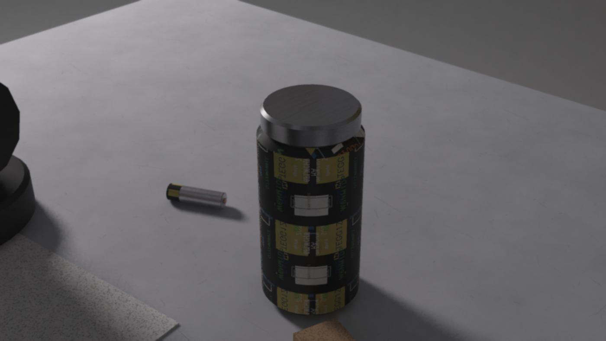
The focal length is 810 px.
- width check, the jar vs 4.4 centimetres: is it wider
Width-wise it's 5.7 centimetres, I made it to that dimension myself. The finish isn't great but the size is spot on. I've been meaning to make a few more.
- Yes
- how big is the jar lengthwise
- 13.2 centimetres
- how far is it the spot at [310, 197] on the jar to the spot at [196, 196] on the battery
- 16.3 centimetres
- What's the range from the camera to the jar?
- 42.5 centimetres
